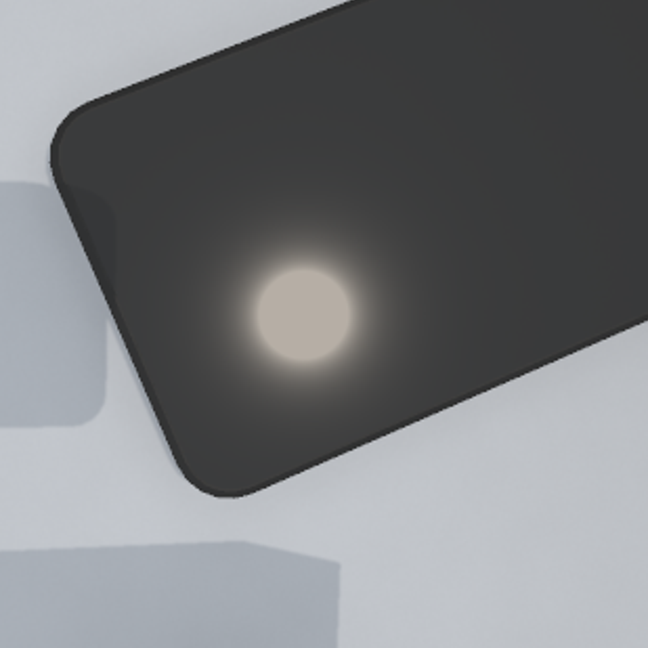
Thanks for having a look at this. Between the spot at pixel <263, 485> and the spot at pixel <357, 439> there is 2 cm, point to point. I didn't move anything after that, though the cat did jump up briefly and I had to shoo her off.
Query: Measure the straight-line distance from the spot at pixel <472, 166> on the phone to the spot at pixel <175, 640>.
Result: 11 cm
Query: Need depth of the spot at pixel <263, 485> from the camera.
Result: 16 cm
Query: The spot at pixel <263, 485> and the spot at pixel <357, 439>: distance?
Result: 2 cm
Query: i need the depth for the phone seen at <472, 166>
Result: 17 cm
